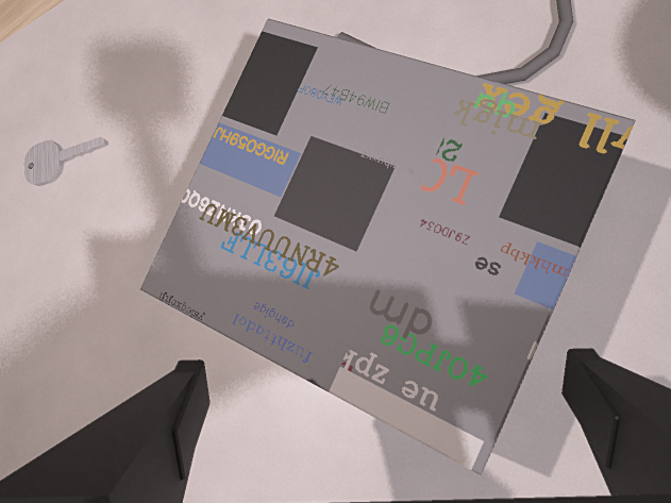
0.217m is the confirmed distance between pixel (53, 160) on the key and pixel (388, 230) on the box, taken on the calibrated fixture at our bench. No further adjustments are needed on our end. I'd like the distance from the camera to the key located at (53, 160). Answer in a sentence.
The depth is 0.319m.

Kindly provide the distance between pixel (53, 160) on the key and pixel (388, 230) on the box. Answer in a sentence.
You said it's 0.217m.

